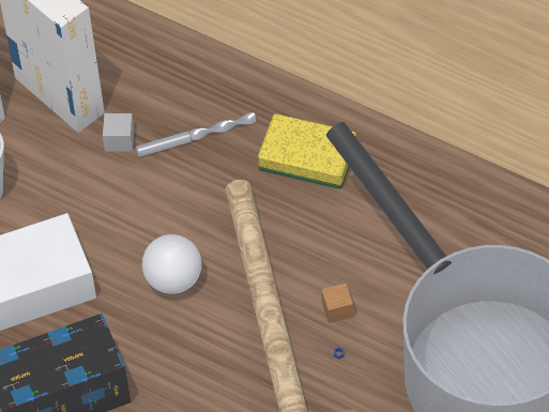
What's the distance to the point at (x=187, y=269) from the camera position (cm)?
It's roughly 232 cm from the lens.
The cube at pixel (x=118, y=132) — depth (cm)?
Depth: 243 cm.
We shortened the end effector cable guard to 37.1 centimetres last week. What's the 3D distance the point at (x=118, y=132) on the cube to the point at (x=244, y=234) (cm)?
Looks like 17 cm.
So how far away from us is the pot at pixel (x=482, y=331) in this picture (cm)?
I'd say 232 cm.
